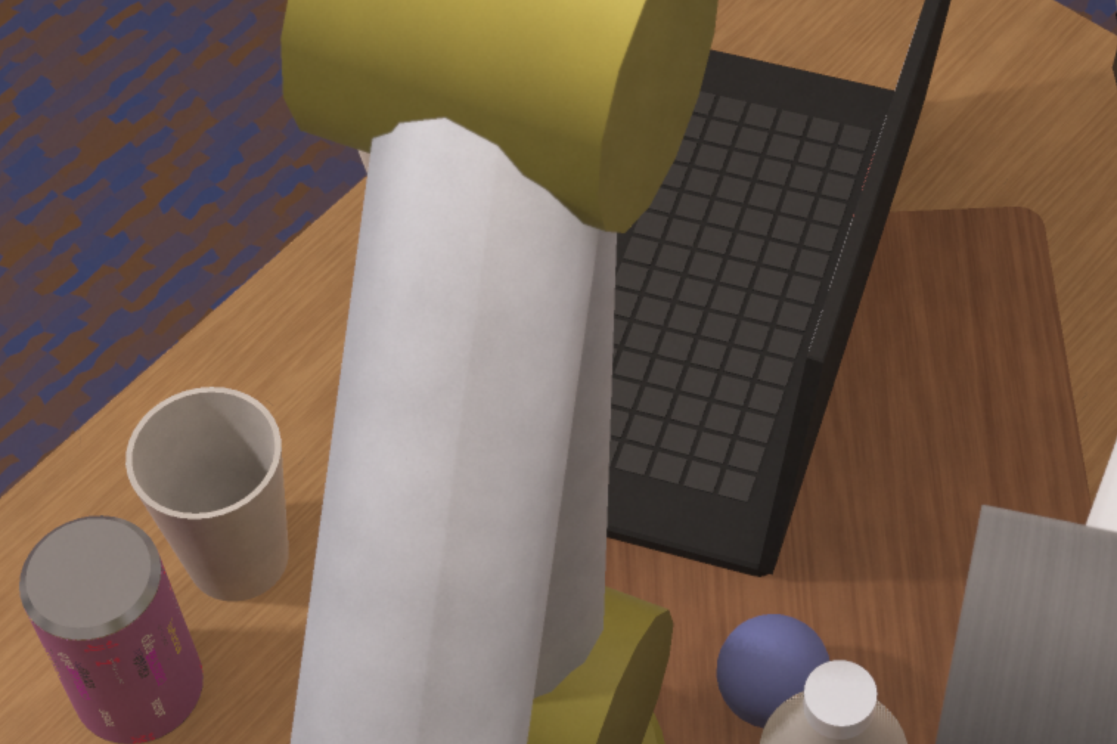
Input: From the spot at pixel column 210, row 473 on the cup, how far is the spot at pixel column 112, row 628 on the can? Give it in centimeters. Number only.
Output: 15.2
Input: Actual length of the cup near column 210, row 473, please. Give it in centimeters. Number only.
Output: 11.2
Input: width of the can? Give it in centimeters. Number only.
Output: 6.4
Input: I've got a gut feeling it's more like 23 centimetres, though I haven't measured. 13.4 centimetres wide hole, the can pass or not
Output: yes
